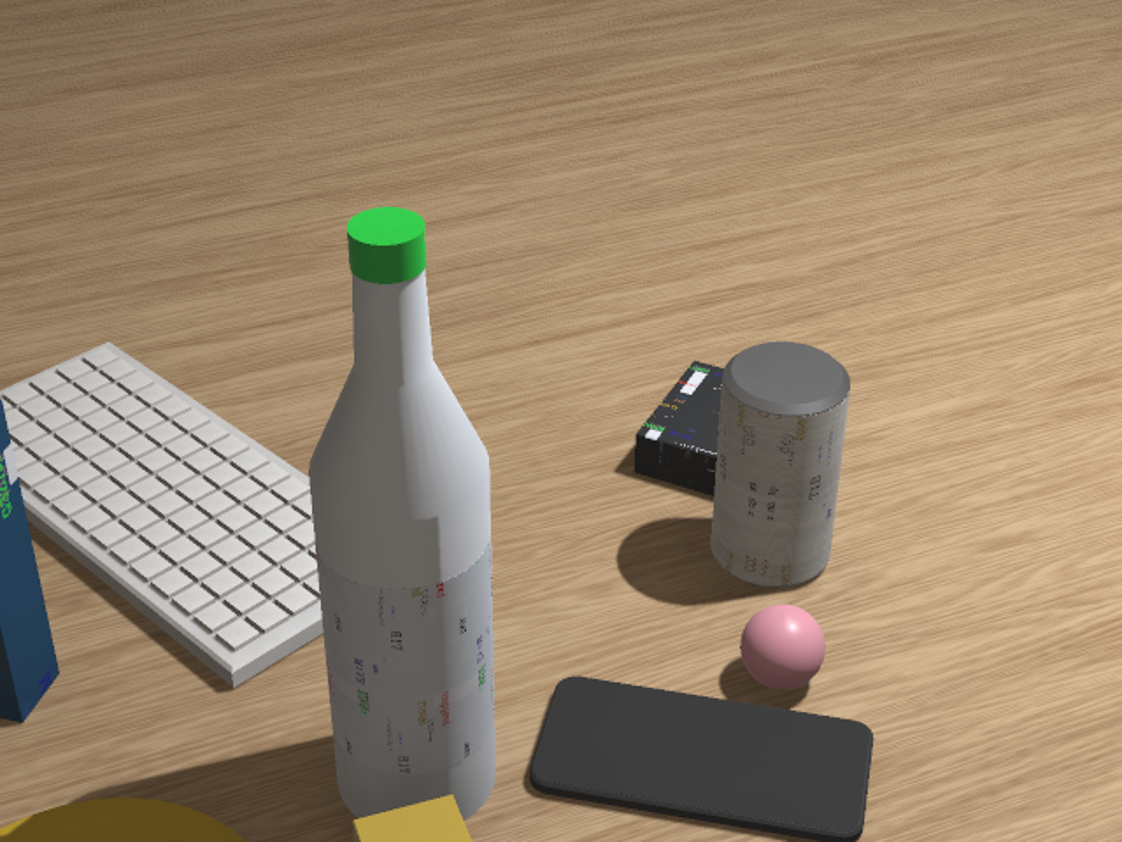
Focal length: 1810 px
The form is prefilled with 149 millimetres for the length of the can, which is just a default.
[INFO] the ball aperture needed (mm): 41
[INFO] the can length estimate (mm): 133
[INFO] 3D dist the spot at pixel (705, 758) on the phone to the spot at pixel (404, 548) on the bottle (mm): 216
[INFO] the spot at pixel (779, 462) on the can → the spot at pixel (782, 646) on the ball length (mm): 97
